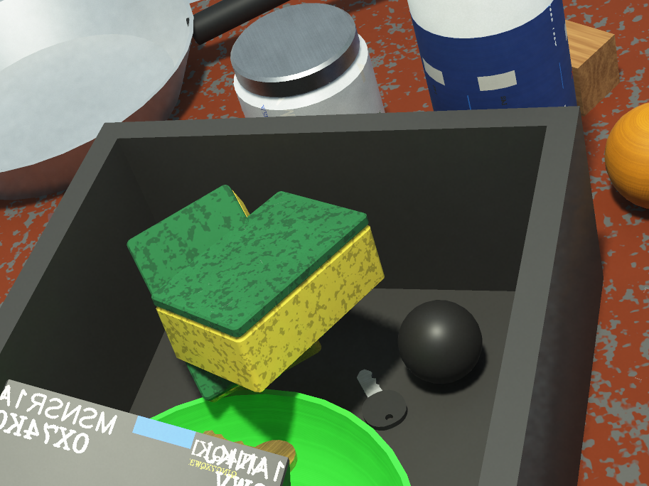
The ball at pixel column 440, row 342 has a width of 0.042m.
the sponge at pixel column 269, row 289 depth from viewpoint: 0.548m
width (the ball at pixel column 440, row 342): 0.042m
